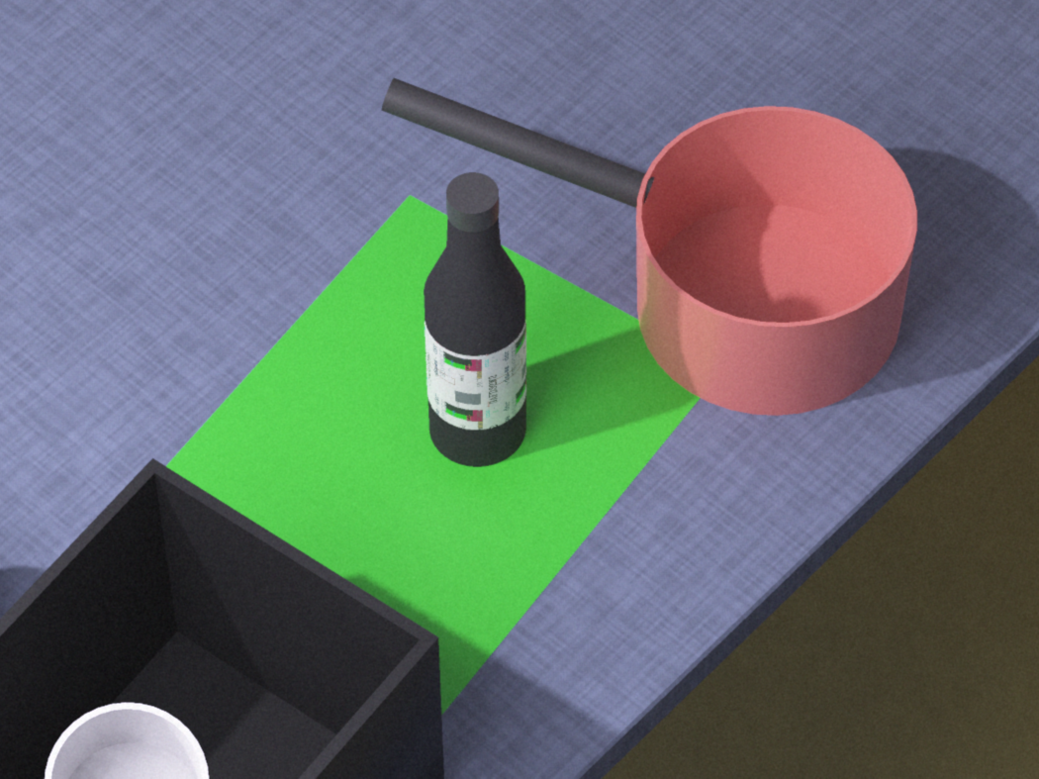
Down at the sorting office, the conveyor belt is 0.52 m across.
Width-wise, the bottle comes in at 0.06 m.
